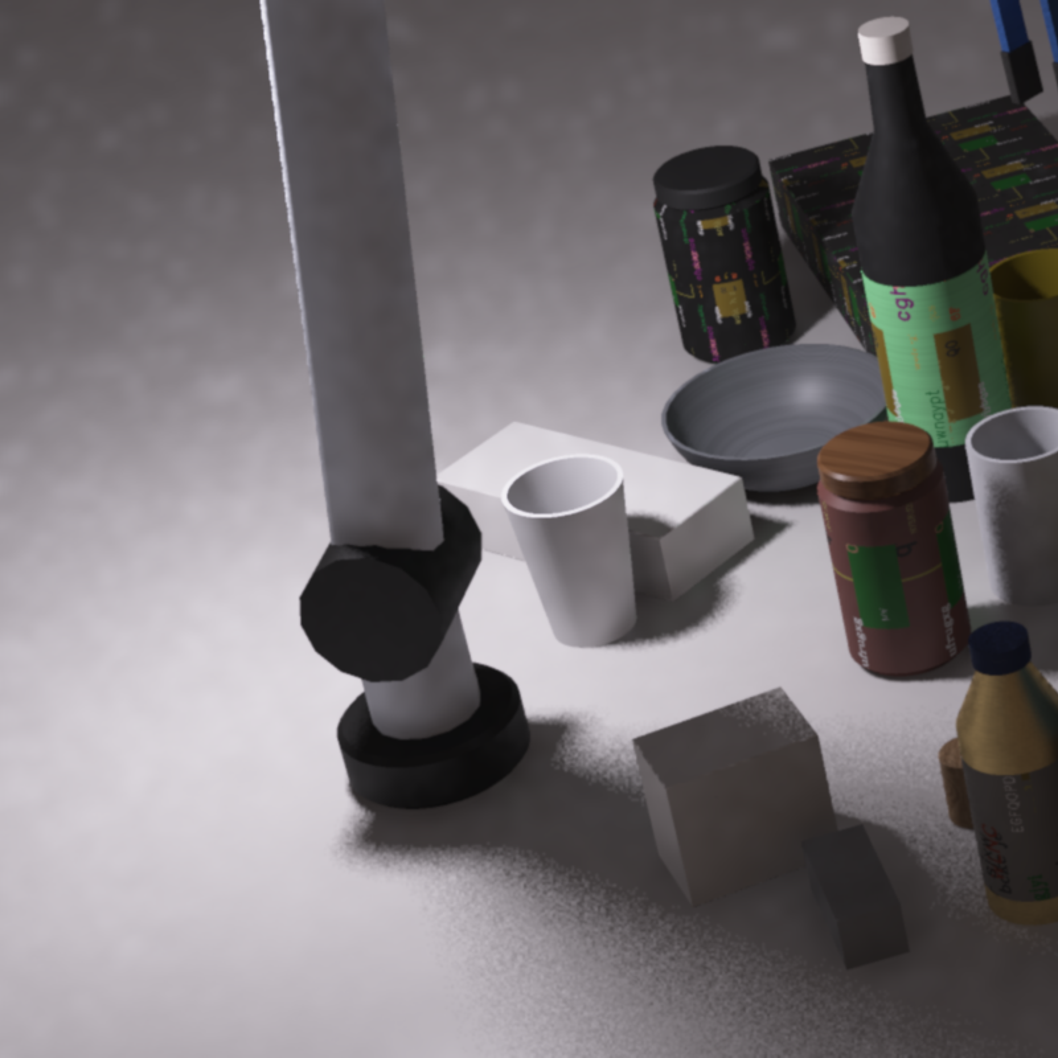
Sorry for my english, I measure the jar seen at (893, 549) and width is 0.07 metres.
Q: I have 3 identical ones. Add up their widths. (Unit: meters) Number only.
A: 0.21
